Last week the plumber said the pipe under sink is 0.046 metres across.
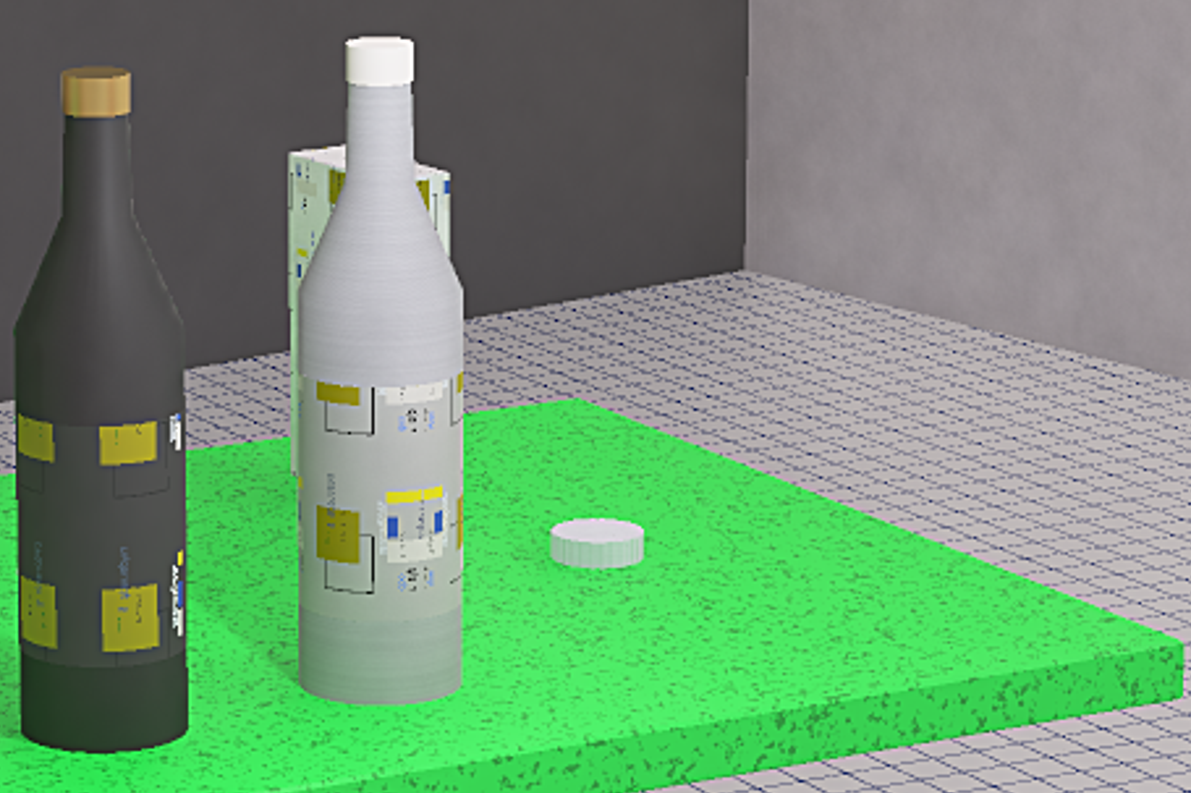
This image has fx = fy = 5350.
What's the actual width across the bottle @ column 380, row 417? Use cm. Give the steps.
Distance ≈ 243.2 cm
Edges: (297, 371), (462, 371)
Size in the image = 462 - 297 = 165 px
Physical size = distance * size in the image / focal length = 243.2 * 165 / 5350 = 7.5 cm
